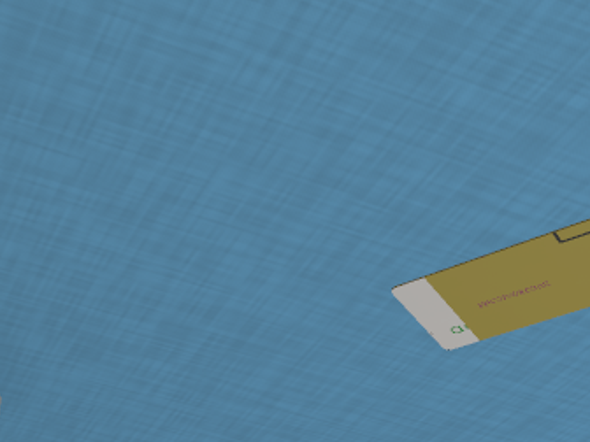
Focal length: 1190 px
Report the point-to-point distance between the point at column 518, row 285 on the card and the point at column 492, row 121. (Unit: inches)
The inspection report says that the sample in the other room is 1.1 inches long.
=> About 3.8 inches, straight-line.
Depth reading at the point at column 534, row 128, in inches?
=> Looks like 16.8 inches.
